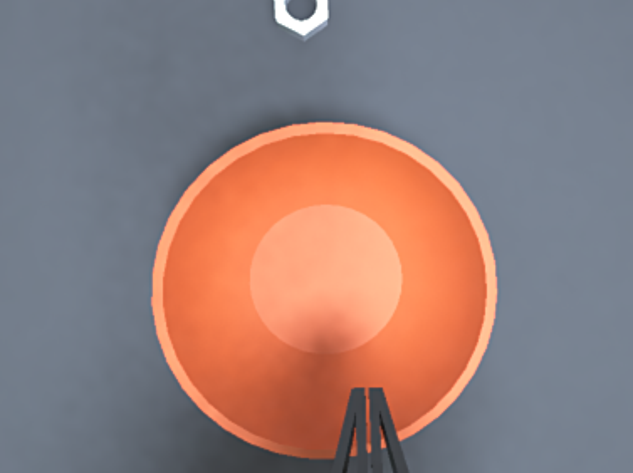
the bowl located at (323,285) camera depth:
18.1cm
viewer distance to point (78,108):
17.9cm
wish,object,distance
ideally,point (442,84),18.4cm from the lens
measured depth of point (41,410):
19cm
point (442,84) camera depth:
17.7cm
